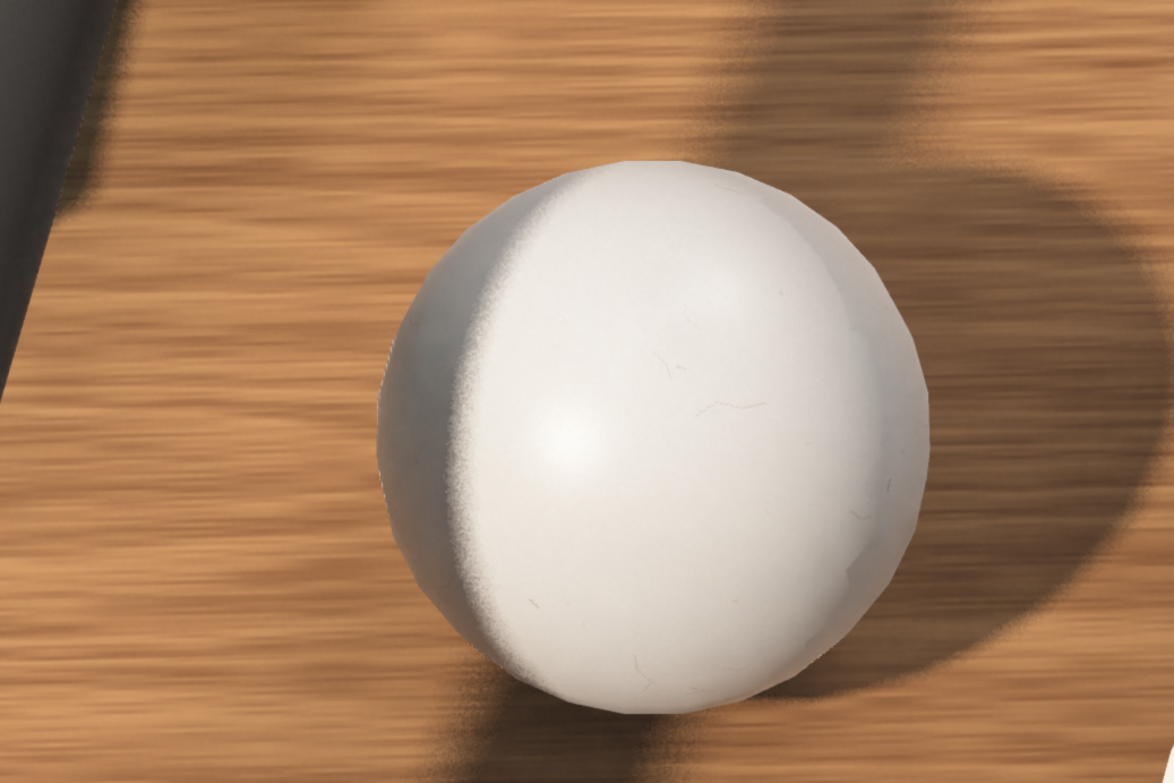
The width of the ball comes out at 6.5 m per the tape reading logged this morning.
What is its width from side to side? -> That 6.5 m doesn't fit this picture. I'd estimate 6.5 cm.
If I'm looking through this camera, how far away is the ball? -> 56 cm.
